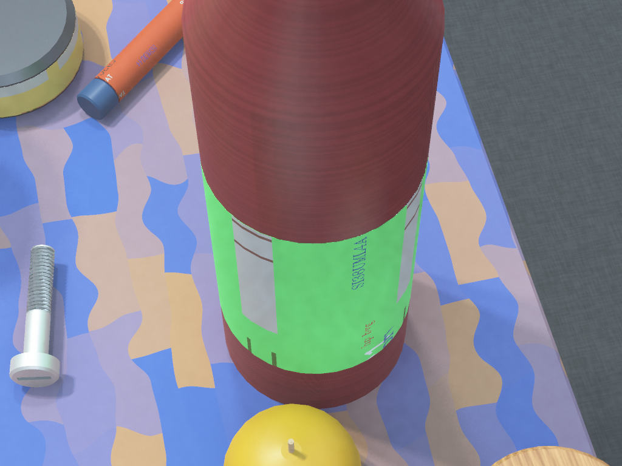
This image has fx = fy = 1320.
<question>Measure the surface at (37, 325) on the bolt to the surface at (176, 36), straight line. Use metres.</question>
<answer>0.187</answer>
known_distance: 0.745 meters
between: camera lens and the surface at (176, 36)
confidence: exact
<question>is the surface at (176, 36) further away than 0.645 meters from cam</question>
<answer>yes</answer>
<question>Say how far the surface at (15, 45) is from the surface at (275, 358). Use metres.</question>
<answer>0.24</answer>
